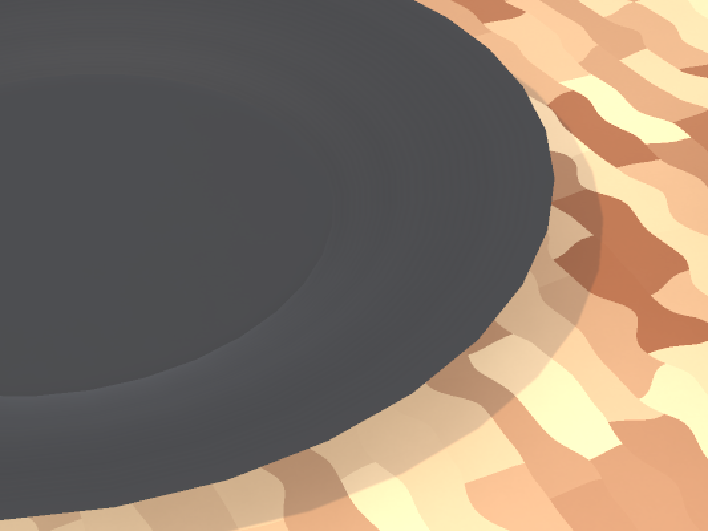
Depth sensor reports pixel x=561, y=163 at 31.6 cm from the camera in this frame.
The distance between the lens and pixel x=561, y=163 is 31.6 cm.
